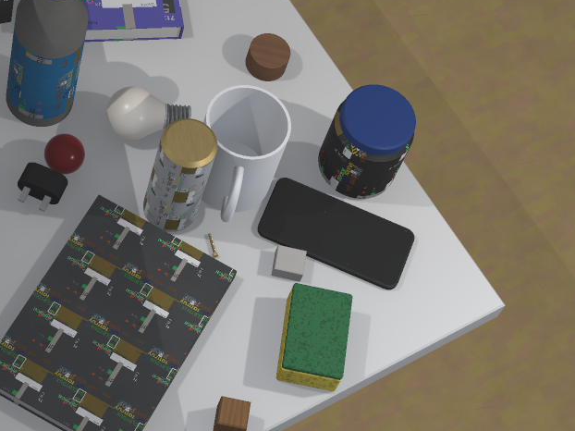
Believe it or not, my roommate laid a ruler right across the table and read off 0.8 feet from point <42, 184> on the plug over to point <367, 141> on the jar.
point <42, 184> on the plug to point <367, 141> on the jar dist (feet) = 0.8
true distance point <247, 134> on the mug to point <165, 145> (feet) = 0.4
